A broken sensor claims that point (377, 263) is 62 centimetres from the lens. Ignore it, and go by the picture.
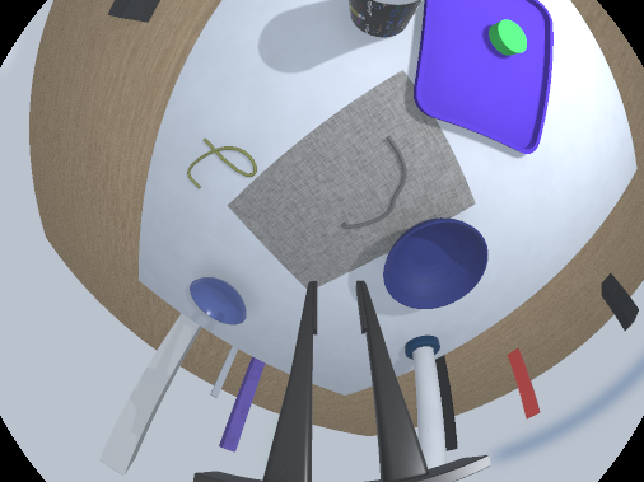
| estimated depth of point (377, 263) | 37.6 centimetres |
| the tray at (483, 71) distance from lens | 18.7 centimetres |
